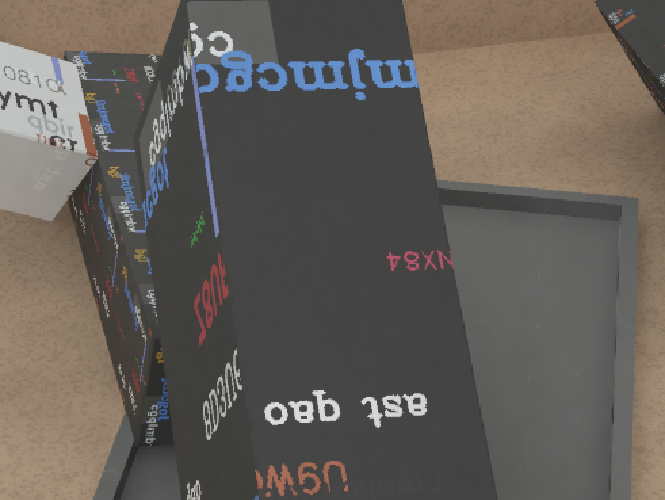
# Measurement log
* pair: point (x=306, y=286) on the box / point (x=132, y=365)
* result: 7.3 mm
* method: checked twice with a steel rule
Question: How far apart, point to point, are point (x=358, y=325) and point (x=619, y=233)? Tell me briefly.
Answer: The distance is about 250 mm.

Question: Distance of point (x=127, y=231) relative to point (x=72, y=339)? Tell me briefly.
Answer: My estimate is 57 mm.

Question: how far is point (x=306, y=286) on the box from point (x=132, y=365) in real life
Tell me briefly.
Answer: 7.3 mm can't be right. It looks like about 132 mm.

